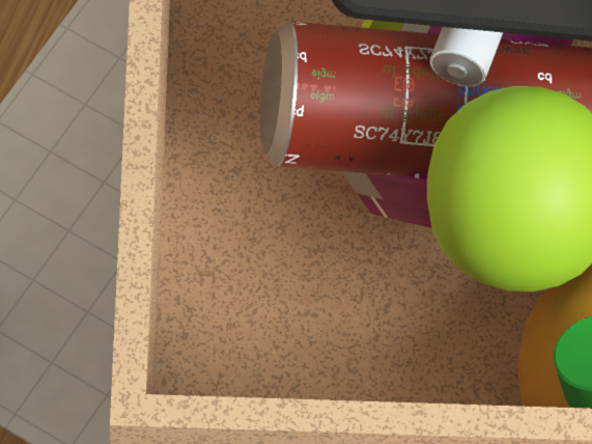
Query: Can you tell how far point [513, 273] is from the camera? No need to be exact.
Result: about 42 inches
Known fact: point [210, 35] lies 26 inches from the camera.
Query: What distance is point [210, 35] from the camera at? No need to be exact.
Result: 26 inches
